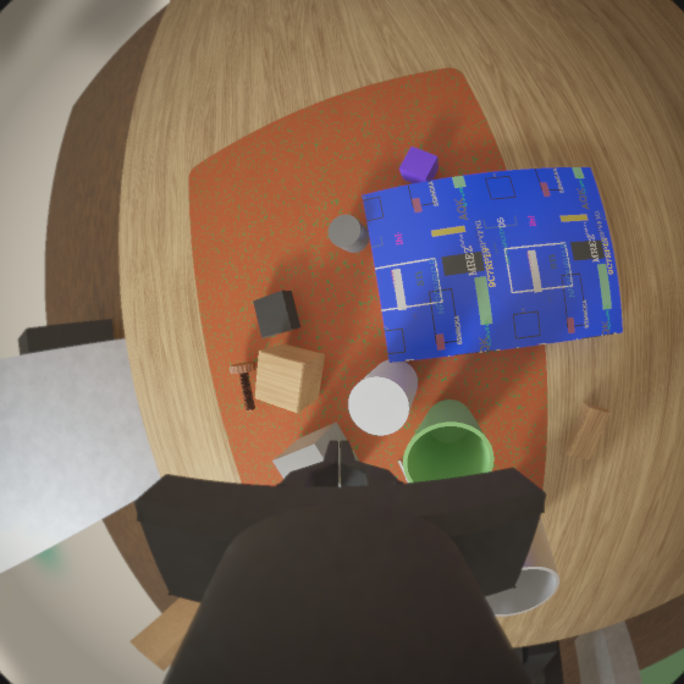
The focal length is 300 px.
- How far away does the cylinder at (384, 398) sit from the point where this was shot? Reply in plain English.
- In camera coordinates, the cylinder at (384, 398) has a depth of 20.4cm.
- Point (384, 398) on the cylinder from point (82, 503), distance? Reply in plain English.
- The segment joining point (384, 398) on the cylinder and point (82, 503) has a length of 144.1cm.
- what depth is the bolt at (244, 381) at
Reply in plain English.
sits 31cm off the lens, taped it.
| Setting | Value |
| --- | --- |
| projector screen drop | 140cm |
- The depth at the bolt at (244, 381) is 31cm.
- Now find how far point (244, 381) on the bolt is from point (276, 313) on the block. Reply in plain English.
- Taking depth into account, point (276, 313) on the block and point (244, 381) on the bolt are 8.7cm apart.
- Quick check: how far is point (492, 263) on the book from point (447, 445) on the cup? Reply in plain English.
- In the real scene, point (492, 263) on the book and point (447, 445) on the cup are separated by 16.8cm, point to point.
